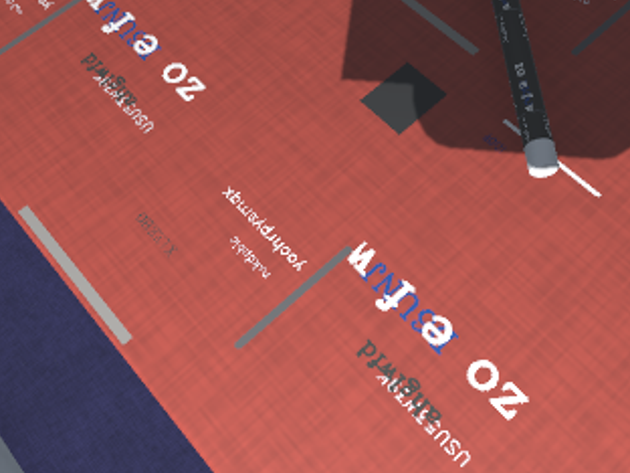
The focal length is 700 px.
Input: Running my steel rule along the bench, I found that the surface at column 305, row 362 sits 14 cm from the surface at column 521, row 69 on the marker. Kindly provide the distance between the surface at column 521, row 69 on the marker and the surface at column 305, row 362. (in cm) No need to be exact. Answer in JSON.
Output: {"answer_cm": 14}
